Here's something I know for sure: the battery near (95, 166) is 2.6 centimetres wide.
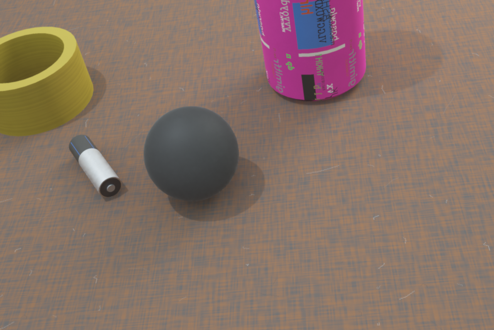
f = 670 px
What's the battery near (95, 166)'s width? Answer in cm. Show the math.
True span ≈ 2.6 cm (as stated)
There's nothing to calculate: the width is 2.6 cm.
